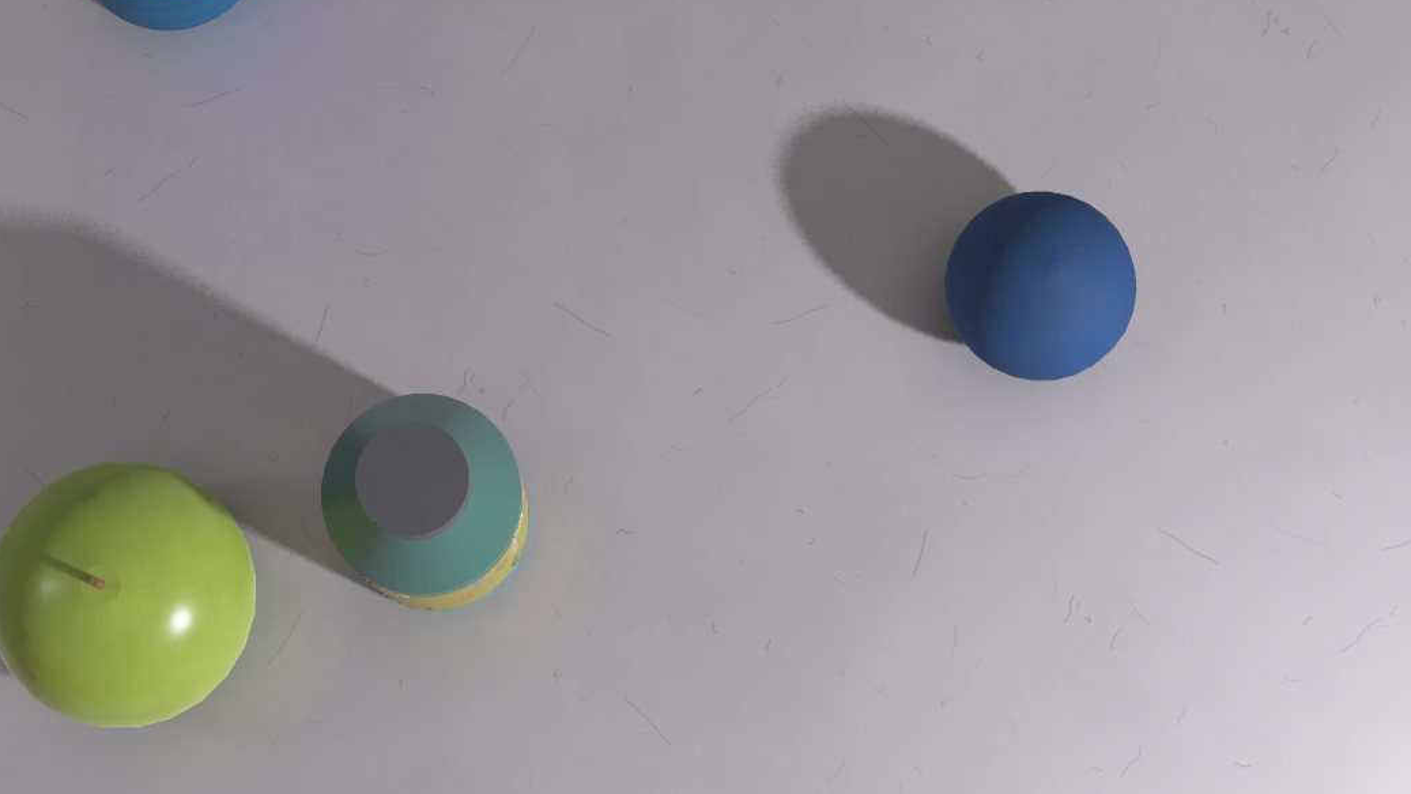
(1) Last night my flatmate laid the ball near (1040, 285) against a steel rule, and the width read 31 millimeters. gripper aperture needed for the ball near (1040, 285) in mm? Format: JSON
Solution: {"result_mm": 31}
